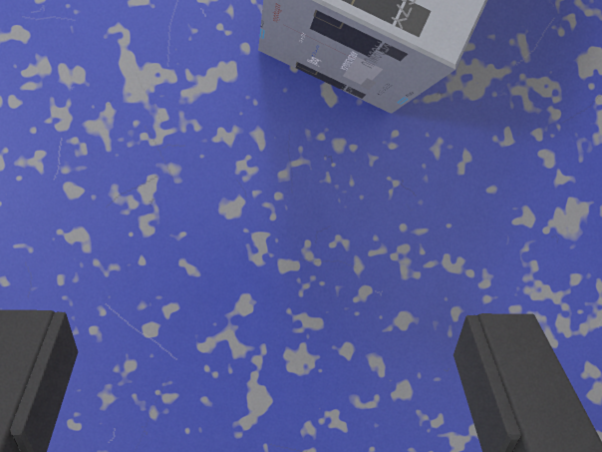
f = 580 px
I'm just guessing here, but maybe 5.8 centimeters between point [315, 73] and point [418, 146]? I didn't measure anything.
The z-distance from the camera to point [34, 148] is 20.1 centimeters.
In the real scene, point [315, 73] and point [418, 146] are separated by 4.6 centimeters, point to point.
